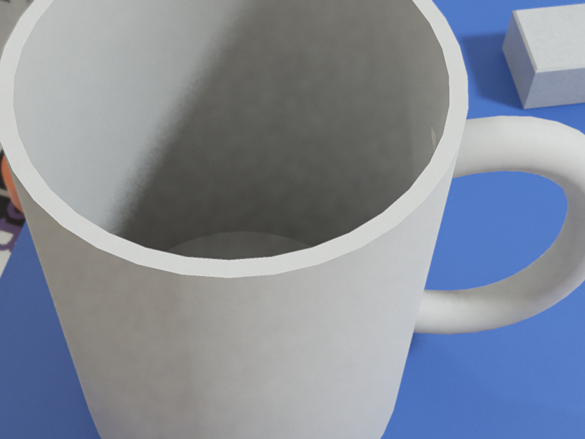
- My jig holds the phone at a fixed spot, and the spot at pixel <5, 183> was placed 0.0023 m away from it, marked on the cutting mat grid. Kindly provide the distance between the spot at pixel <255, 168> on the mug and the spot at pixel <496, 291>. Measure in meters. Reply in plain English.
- Looks like 0.063 m.
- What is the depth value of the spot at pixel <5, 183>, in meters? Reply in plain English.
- 0.0023 m can't be right. It looks like about 0.57 m.
